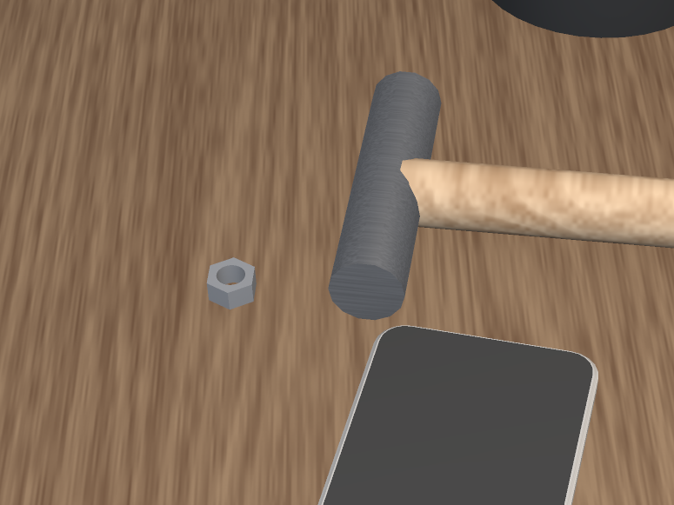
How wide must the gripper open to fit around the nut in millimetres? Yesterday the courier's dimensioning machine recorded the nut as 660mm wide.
That 660mm doesn't fit this picture. I'd estimate 17mm.
